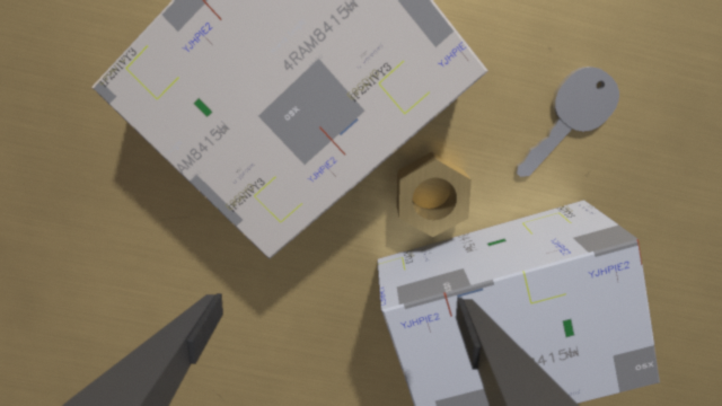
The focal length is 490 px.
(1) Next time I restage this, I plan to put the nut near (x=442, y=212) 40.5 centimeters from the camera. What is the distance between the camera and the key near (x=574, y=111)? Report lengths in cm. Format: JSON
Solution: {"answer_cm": 22.5}
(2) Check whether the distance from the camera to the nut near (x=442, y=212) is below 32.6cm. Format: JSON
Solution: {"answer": true}
